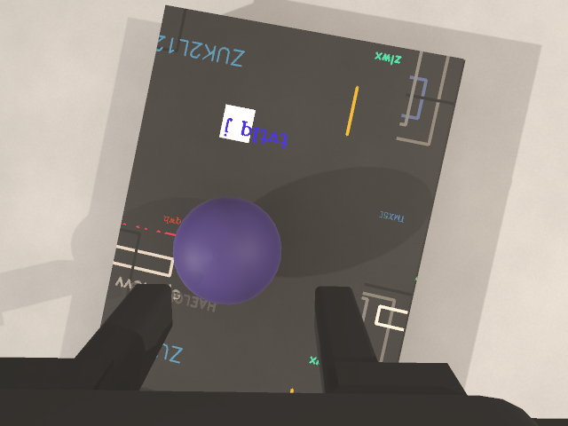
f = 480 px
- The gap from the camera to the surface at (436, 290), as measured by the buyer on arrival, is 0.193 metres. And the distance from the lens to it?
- 0.193 metres.
